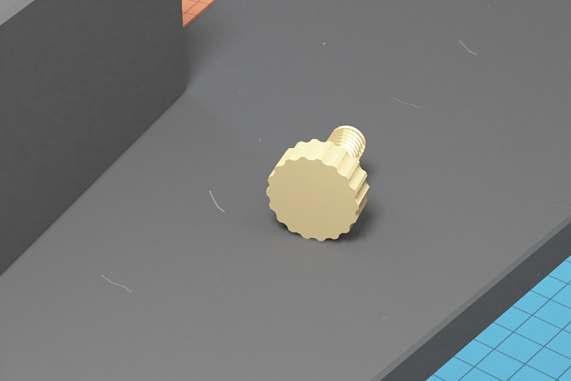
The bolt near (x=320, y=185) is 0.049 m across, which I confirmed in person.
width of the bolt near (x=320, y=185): 0.049 m
